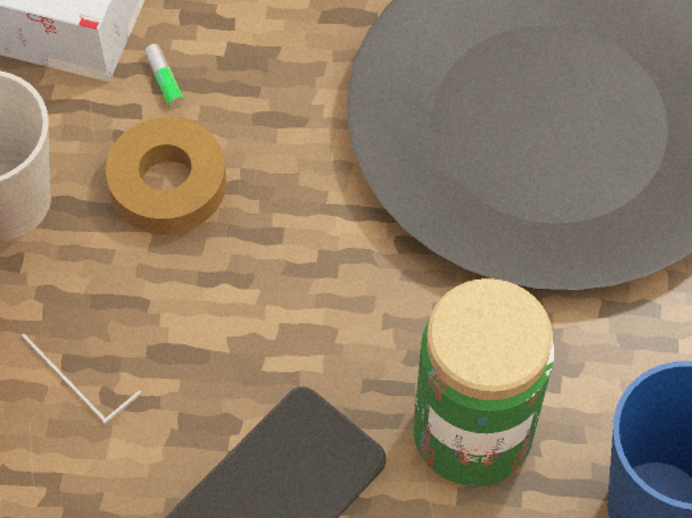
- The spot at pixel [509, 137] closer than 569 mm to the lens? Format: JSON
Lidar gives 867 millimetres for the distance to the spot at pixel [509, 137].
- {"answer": false}
